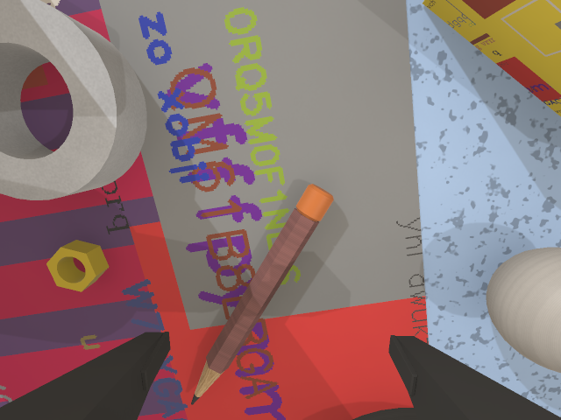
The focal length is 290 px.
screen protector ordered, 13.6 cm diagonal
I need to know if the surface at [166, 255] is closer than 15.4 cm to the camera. yes
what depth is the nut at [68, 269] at 11.3 cm
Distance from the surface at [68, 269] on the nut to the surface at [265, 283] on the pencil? 7.7 cm
